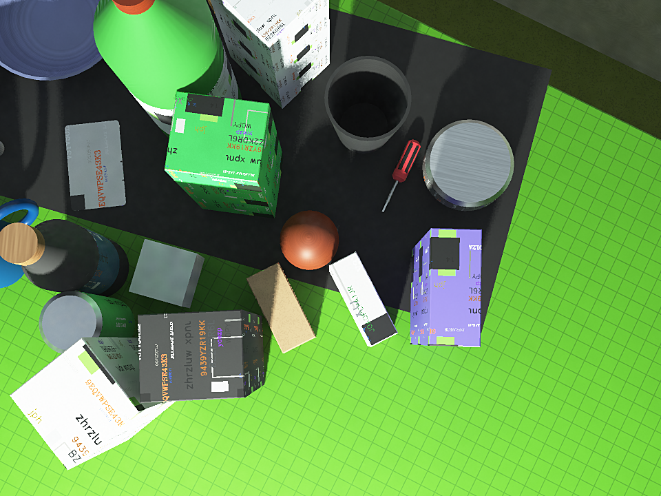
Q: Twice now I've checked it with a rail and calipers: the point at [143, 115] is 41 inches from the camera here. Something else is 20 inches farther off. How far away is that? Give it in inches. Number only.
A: 61
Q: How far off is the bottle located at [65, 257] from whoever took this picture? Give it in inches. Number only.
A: 32.6
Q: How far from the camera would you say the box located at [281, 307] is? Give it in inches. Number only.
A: 38.4
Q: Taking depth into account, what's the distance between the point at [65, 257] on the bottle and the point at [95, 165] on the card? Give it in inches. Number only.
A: 9.1
